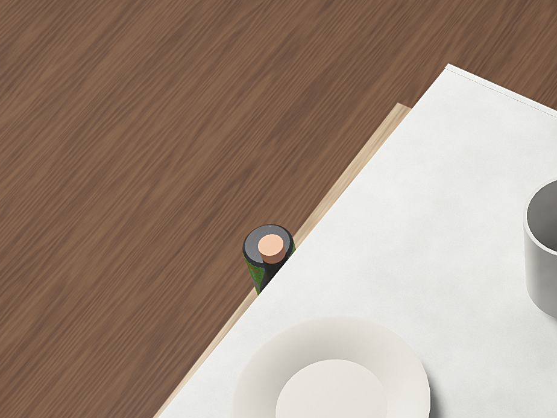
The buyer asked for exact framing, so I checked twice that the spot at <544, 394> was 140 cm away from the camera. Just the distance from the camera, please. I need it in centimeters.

140 cm

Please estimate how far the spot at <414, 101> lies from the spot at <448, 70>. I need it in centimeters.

212.9 cm

